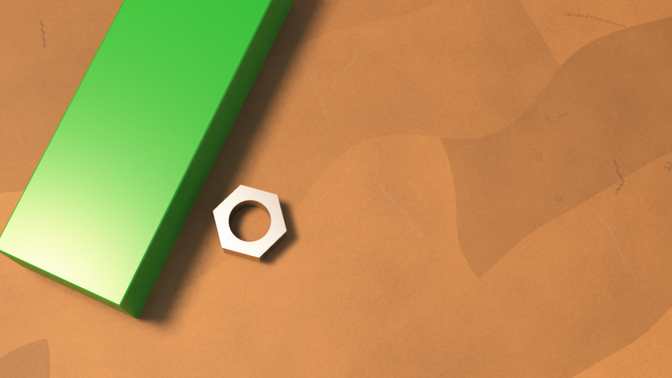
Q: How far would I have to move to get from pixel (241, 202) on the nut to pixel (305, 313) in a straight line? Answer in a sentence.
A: The vector from pixel (241, 202) on the nut to pixel (305, 313) has a length of 3.8 cm.
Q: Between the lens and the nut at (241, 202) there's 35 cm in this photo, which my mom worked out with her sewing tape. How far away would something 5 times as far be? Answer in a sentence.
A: It works out to 175 cm.
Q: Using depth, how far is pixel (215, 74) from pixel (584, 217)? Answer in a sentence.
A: The straight-line distance between pixel (215, 74) and pixel (584, 217) is 12 cm.
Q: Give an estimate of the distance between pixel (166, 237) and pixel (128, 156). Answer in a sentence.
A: A string stretched from pixel (166, 237) to pixel (128, 156) would measure 2.7 cm.
